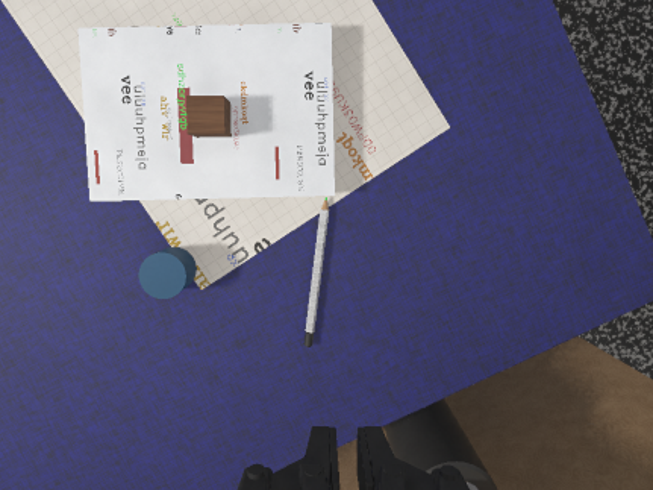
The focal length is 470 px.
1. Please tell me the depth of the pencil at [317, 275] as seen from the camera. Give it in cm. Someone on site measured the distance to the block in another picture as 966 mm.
Approx. 44.1 centimetres.
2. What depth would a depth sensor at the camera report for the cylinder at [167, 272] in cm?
Approx. 40.9 centimetres.
